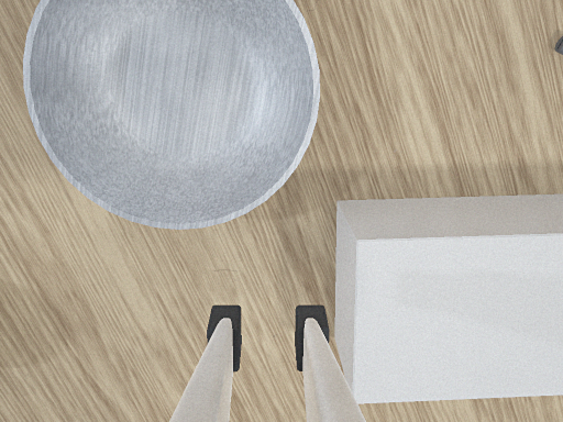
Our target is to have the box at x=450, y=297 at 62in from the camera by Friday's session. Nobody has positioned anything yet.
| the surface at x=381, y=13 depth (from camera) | 10.5in. |
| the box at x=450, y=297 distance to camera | 9.7in. |
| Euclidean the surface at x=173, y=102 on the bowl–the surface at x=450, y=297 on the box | 6.6in. |
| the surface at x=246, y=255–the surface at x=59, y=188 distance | 4.3in. |
